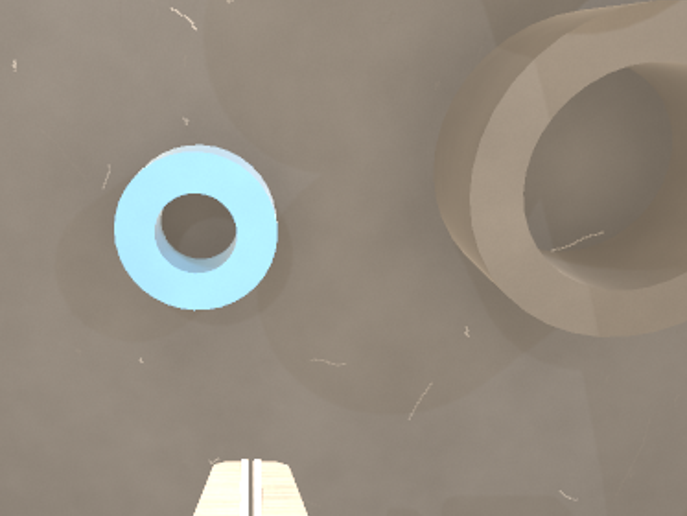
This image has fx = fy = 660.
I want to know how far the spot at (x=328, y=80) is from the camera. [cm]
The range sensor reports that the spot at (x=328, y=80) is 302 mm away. 30.2 centimeters
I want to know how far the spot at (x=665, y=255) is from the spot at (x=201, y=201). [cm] approx. 20.4 centimeters
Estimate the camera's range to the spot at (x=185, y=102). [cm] approx. 29.6 centimeters
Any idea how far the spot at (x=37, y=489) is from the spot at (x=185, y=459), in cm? approx. 8.5 centimeters
